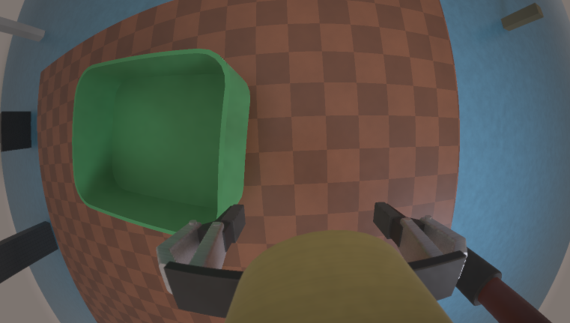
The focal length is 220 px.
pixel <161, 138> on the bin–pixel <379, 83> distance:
27.7 centimetres
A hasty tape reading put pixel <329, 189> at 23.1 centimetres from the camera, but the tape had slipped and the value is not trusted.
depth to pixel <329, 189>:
24.5 centimetres
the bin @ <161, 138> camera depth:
24.4 centimetres
